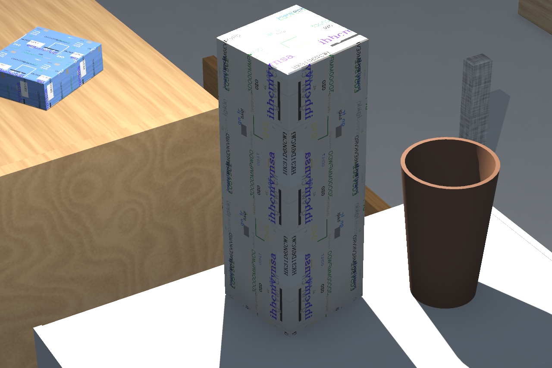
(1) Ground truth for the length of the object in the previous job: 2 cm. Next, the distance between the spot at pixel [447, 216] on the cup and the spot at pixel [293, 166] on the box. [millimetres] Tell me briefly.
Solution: Close to 120 millimeters.
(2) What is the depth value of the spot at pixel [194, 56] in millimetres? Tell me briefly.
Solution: I'd estimate 4260 millimeters.
